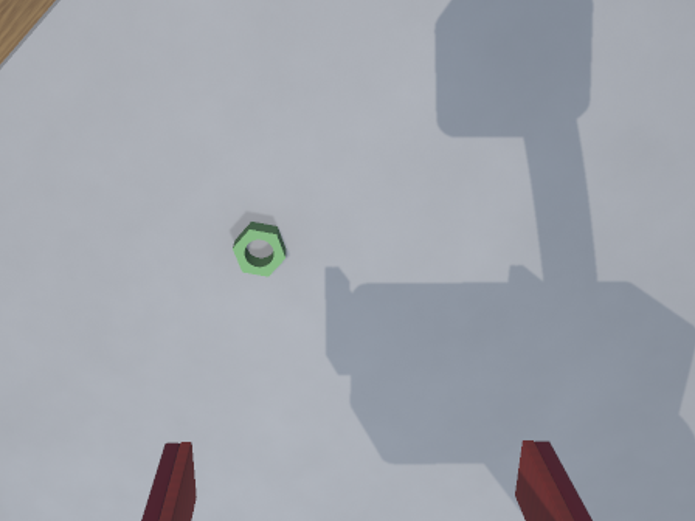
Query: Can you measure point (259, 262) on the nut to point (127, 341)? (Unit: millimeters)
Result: approx. 99 millimeters
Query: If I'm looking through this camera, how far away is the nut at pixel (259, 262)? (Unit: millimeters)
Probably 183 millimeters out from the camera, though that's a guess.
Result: approx. 381 millimeters
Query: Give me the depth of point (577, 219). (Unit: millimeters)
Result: approx. 389 millimeters
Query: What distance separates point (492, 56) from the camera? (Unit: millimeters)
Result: approx. 353 millimeters
